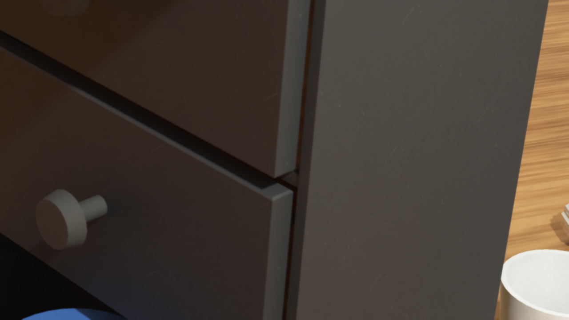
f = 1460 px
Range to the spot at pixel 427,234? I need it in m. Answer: 0.668 m
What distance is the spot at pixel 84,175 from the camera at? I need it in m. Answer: 0.676 m
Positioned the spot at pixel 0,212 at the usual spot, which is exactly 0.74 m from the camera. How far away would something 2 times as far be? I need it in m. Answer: 1.48 m
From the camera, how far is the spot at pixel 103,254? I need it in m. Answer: 0.685 m
